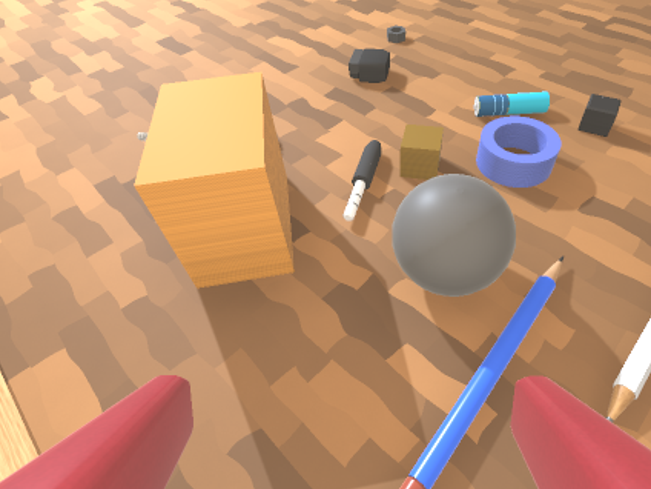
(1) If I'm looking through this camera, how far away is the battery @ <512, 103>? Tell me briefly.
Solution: Roughly 28.5 centimetres.
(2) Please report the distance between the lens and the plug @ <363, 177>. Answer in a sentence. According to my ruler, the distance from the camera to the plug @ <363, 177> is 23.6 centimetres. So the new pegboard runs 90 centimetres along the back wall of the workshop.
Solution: It's 23.6 centimetres, as stated.
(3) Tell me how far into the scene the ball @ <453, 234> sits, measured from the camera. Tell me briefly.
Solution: 15.5 centimetres from the camera.
